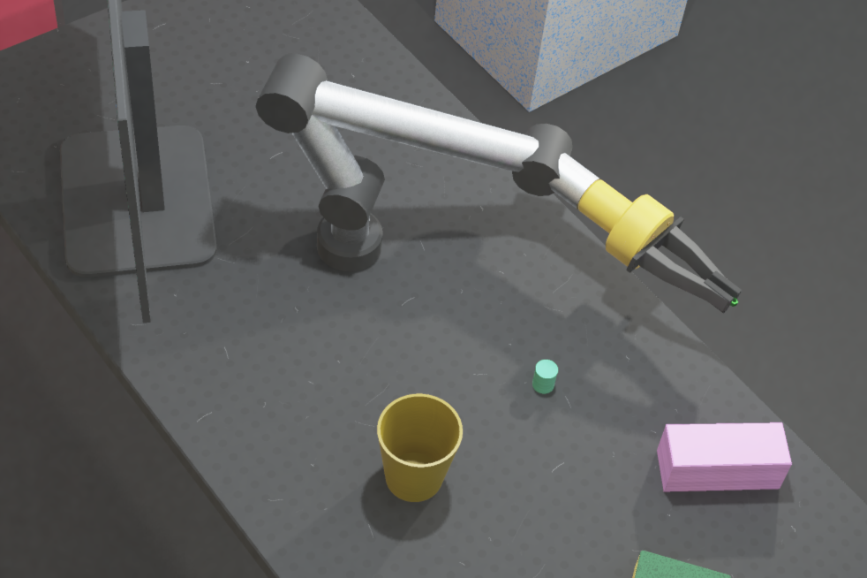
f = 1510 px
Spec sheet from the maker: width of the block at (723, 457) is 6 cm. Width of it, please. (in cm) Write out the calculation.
Physical span = 6.0 cm (from the question)
No estimate is needed, so the answer is 6.0 cm.
